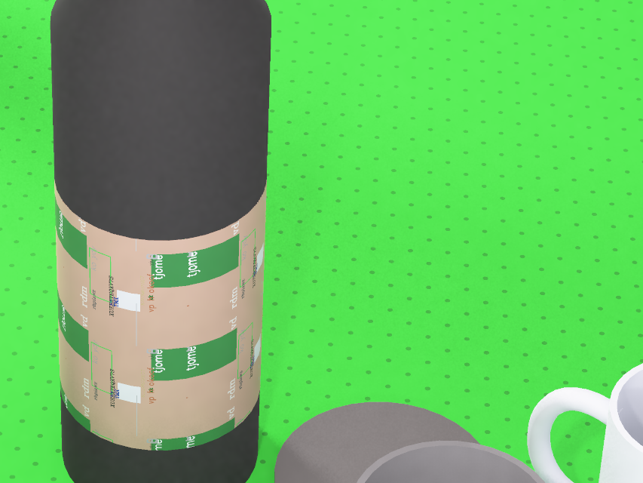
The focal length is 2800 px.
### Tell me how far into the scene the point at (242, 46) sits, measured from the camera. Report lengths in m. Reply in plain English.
The camera is separated from the point at (242, 46) by 1.091 m.

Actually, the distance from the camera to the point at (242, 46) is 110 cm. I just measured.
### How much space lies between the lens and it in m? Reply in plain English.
The depth of the point at (242, 46) is 1.1 m.

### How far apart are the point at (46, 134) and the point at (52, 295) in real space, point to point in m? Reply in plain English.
The Euclidean distance from the point at (46, 134) to the point at (52, 295) measures 0.13 m.

